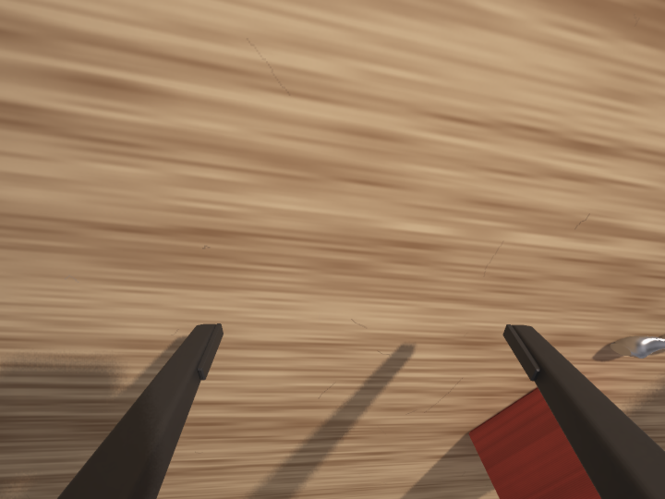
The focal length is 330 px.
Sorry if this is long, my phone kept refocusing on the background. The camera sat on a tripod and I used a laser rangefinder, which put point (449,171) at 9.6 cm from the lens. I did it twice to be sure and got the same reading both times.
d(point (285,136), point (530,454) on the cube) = 17.5 cm
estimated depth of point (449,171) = 9.6 cm
